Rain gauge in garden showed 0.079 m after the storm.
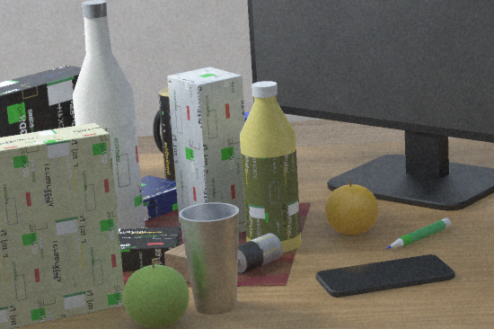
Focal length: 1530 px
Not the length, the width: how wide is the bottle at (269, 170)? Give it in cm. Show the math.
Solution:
Depth ≈ 186.0 cm
Edge pixels: (241, 168), (297, 165)
Size in the image = √((297 − 241)² + (168 − 165)²) = 56 px
Physical size = depth × size in the image ÷ focal length = 186.0 × 56 ÷ 1530 = 6.8 cm
